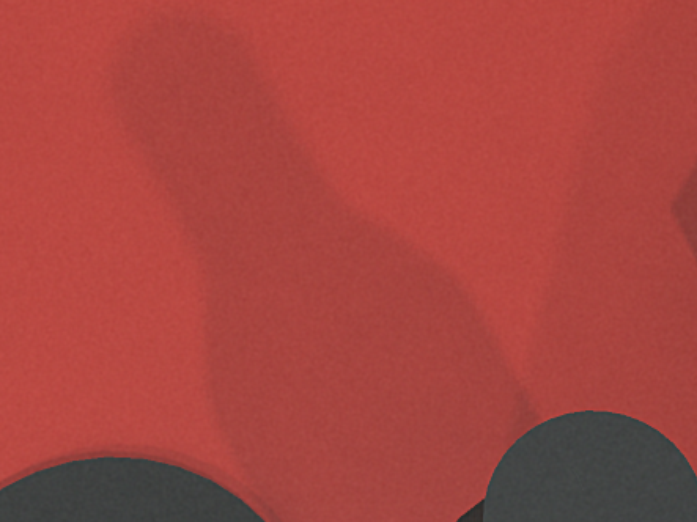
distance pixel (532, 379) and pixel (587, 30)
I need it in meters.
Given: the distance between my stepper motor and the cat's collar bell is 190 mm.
approx. 0.088m
